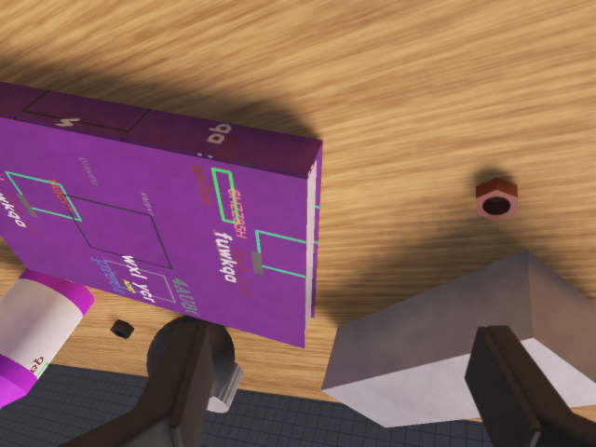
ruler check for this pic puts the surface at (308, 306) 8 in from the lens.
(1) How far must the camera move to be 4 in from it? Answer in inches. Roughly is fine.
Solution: 4 in.
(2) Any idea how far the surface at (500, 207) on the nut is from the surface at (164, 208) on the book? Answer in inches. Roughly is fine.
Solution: Roughly 5 in.
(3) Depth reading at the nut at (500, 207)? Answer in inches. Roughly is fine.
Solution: Roughly 5 in.
